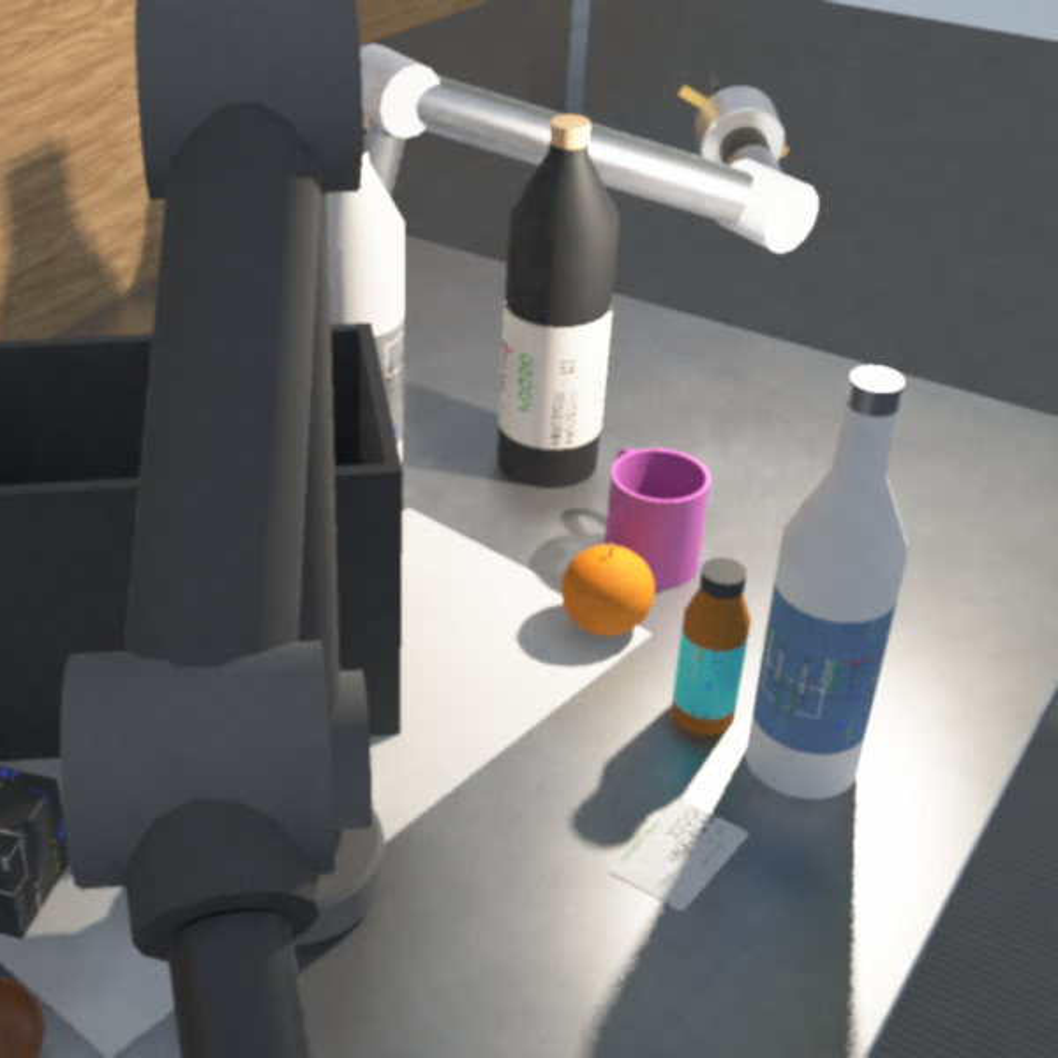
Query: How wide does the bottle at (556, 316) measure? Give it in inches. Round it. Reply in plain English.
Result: I'd put it at 3 in.
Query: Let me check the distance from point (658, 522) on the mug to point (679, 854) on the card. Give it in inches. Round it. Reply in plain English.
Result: My estimate is 11 in.
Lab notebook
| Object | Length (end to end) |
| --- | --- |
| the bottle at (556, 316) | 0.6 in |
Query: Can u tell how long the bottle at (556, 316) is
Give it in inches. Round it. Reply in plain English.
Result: I think there's been a mix-up: it looks like 12 in, not 0.6 in.
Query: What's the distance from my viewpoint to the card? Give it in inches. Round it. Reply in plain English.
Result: Depth: 41 in.
